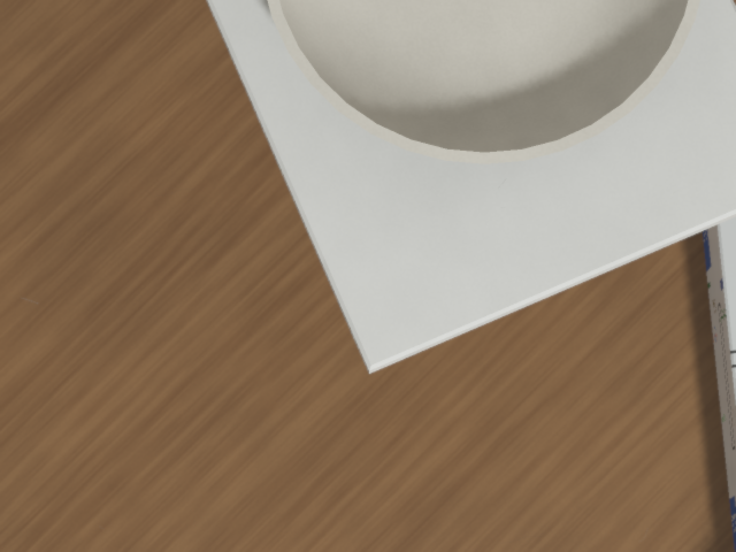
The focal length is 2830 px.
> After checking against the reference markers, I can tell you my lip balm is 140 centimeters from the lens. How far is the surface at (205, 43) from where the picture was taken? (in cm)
approx. 99.8 centimeters
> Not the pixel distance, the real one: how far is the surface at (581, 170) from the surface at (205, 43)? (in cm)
approx. 28.5 centimeters
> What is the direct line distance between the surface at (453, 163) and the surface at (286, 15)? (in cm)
approx. 6 centimeters
